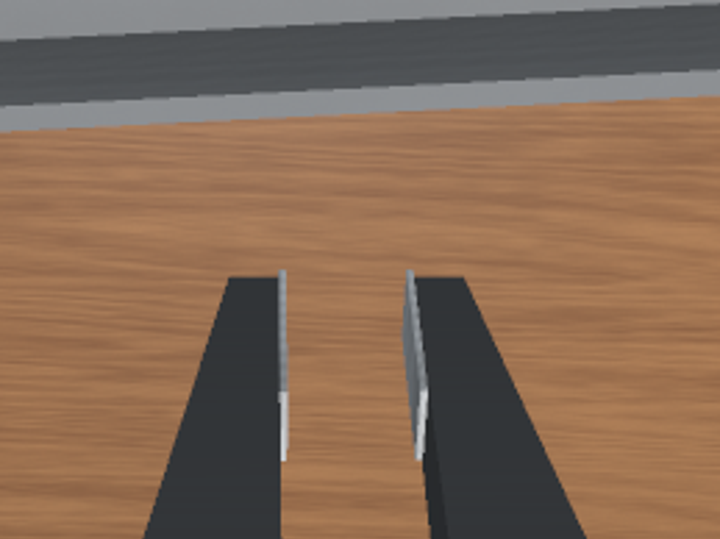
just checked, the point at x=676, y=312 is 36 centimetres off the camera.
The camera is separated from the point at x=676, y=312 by 36 centimetres.
